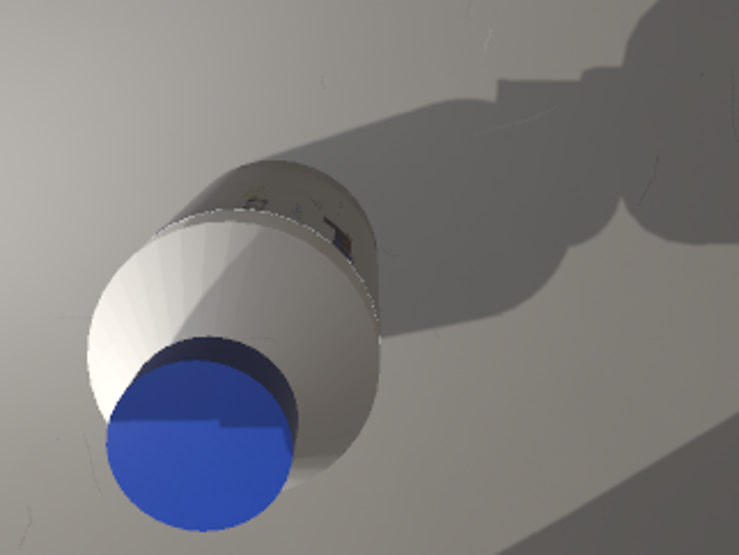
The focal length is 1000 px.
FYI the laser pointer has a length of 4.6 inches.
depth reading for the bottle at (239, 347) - 6.7 inches
